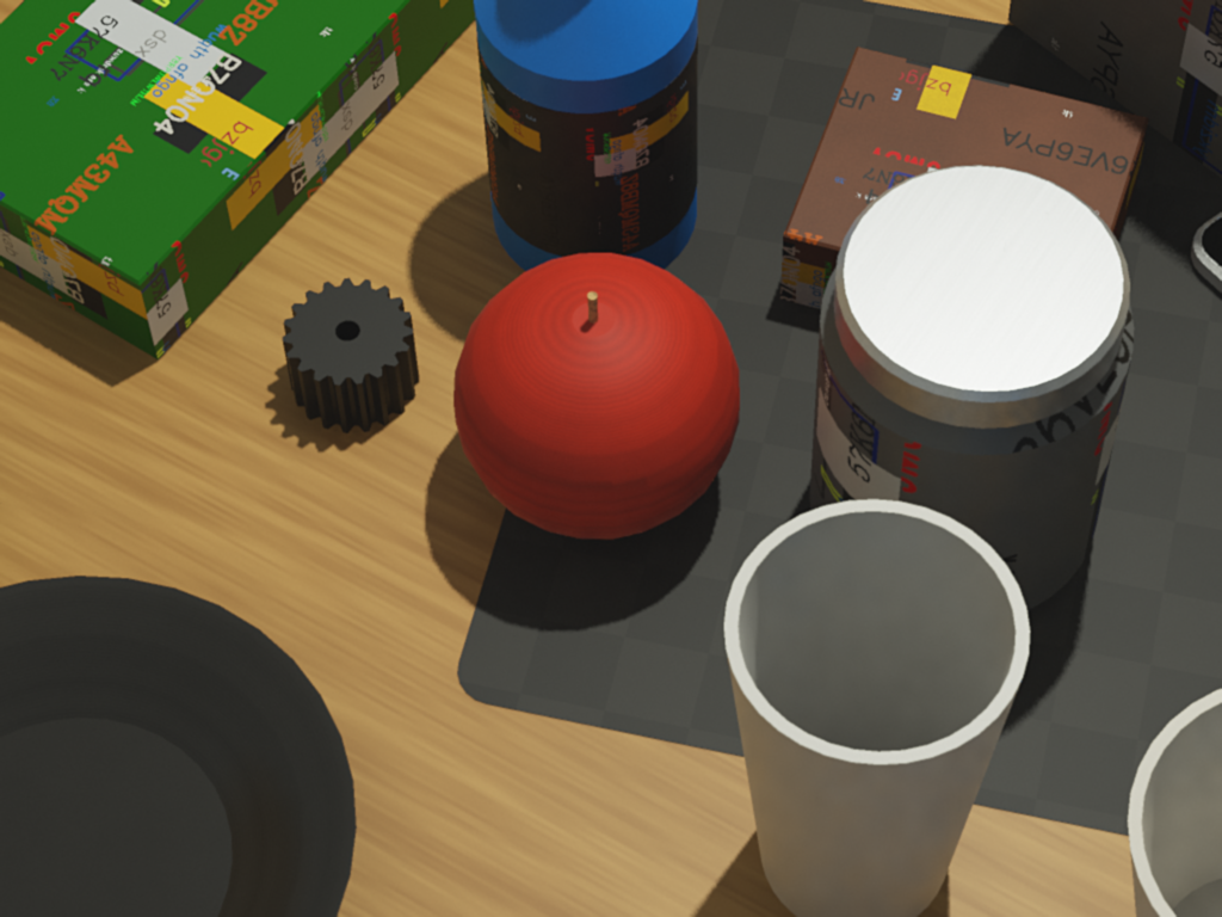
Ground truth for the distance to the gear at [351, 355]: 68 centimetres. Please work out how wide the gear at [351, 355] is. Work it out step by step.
Depth ≈ 68.0 cm (given)
Endpoints: (288, 367), (414, 344)
Size in pixels = √((414 − 288)² + (367 − 344)²) = 128 px
Focal length ≈ 3100 px
True size = depth × size in pixels ÷ focal length = 68.0 × 128 ÷ 3100 = 2.8 cm
